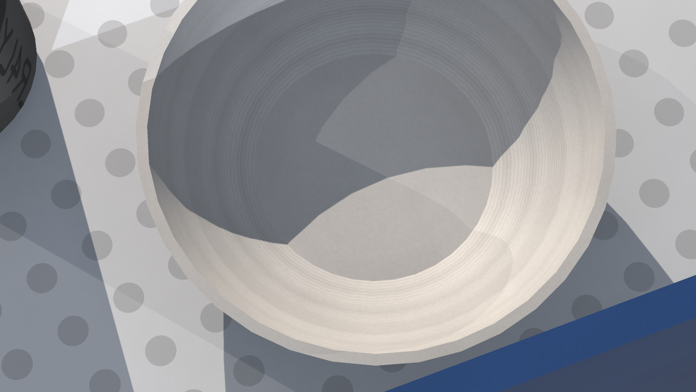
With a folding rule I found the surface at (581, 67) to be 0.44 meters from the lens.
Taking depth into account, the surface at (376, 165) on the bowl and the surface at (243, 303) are 0.064 meters apart.
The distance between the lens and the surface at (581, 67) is 0.44 meters.
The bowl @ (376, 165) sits 0.462 meters from the camera.
